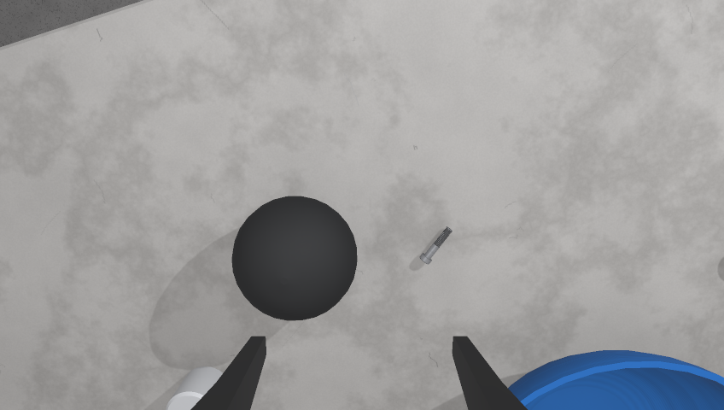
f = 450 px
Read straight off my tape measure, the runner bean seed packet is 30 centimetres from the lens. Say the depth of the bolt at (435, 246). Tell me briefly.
Roughly 23.1 centimetres.

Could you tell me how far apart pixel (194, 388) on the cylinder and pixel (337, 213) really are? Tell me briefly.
That's roughly 12.1 centimetres.

